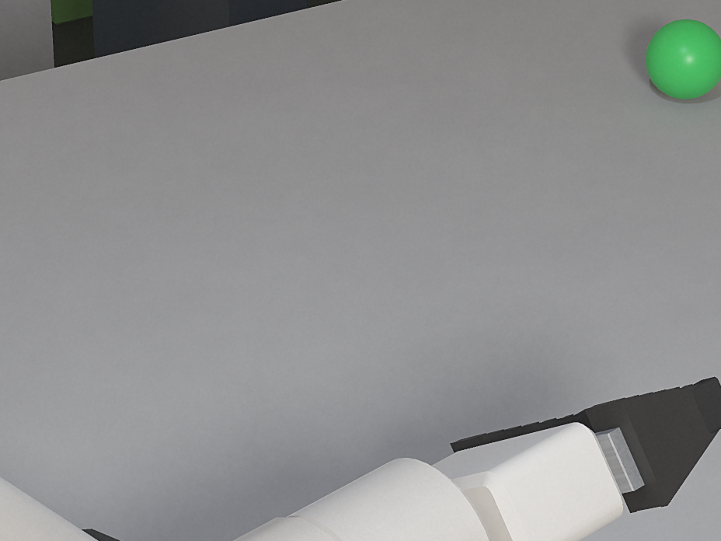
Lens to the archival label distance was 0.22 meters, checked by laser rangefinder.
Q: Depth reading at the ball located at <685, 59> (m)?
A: Roughly 1.43 meters.
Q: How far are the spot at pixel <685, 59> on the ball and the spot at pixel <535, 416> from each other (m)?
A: Roughly 0.33 meters.
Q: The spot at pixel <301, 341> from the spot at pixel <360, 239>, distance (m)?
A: Roughly 0.1 meters.
